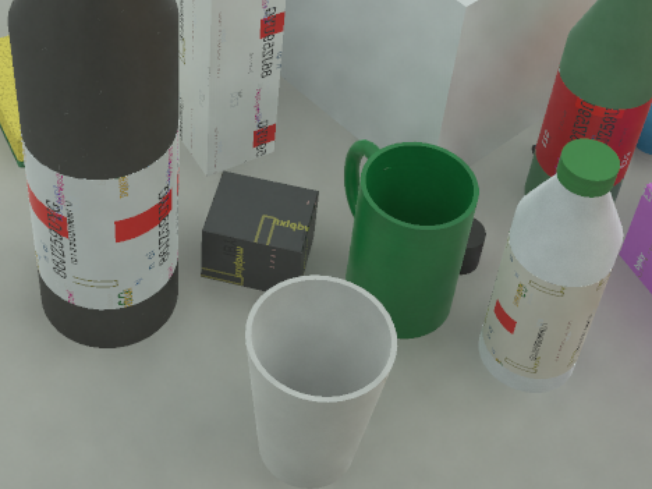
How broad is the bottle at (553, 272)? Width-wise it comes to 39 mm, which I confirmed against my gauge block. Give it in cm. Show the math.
Actual span = 3.9 cm (given)
There's nothing to calculate: the width is 3.9 cm.
